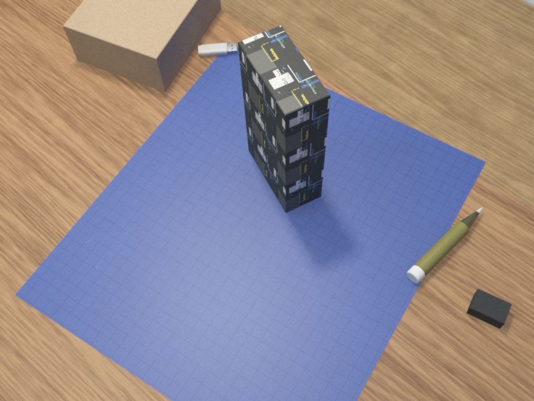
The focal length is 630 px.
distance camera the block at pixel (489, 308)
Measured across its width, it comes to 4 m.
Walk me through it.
4 m can't be right, so I'll go by the picture.
Actual size ≈ 3.5 cm
Edge pixels: (471, 300), (506, 316)
Size in the image = sqrt((506 - 471)^2 + (316 - 300)^2) = 38 px
Depth = focal length * actual size / size in the image = 630 * 3.5 / 38 = 58.0 cm
